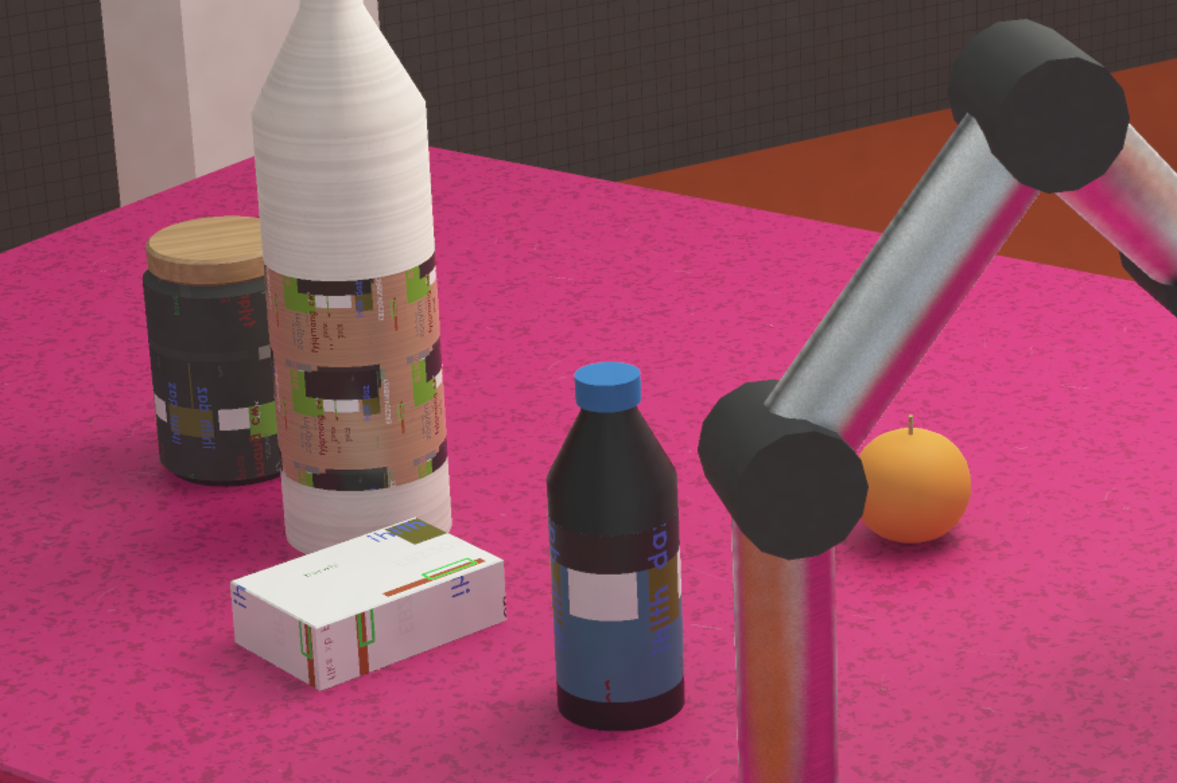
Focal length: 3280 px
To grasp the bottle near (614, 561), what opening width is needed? 0.06 m.
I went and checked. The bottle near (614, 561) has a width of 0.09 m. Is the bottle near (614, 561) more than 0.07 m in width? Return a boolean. True
